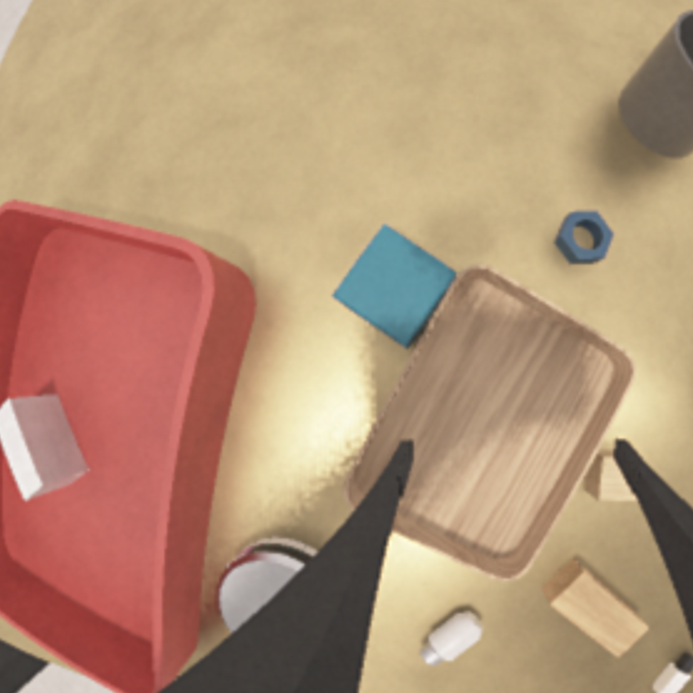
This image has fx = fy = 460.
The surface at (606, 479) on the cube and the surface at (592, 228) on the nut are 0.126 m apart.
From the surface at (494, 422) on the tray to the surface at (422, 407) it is 0.036 m.
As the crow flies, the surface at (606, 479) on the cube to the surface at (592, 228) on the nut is 0.126 m.
